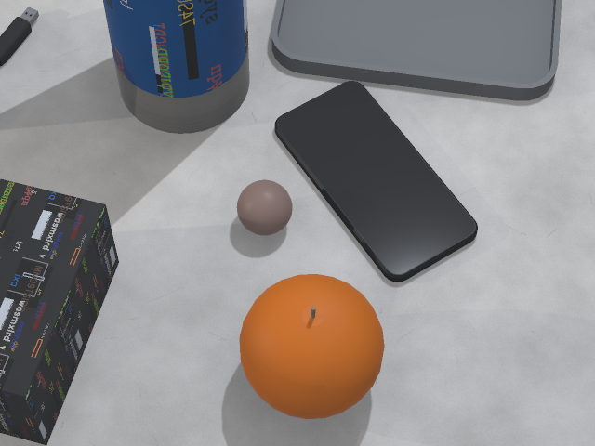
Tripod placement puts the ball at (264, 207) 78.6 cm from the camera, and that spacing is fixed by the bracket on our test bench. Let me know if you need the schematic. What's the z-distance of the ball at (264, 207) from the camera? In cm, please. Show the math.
Distance = 78.6 cm (given)
So the depth is 78.6 cm.
